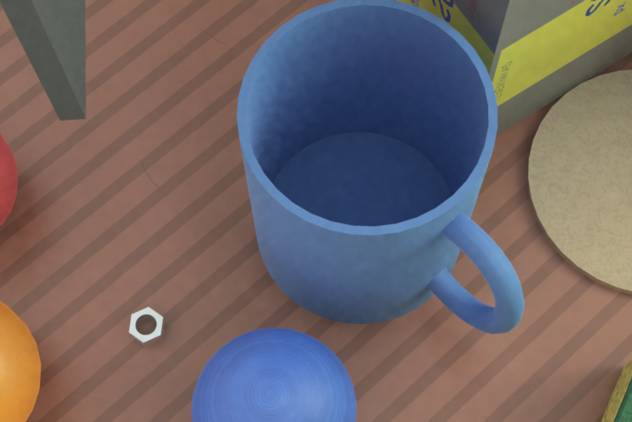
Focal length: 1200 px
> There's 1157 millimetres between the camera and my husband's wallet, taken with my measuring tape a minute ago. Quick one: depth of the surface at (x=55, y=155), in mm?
514 millimetres
